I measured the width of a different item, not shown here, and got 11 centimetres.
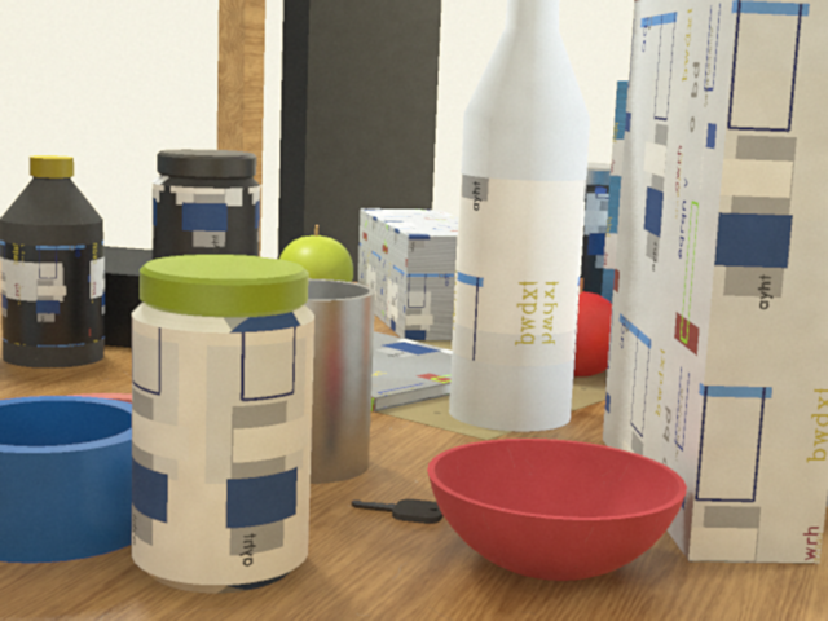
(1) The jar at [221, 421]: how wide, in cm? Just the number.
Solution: 7.1
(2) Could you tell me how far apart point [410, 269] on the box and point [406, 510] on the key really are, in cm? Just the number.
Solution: 40.5
